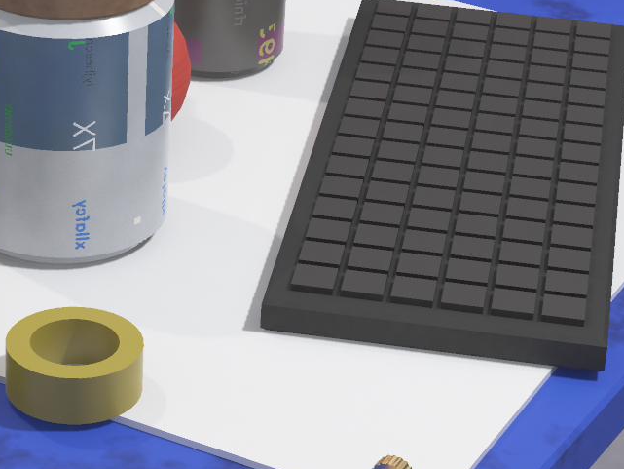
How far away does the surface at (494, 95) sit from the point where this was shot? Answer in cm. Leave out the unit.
107.5
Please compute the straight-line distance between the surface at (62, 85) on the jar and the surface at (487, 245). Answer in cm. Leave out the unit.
17.8
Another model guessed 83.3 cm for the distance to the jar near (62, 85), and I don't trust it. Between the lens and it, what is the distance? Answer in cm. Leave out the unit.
90.9
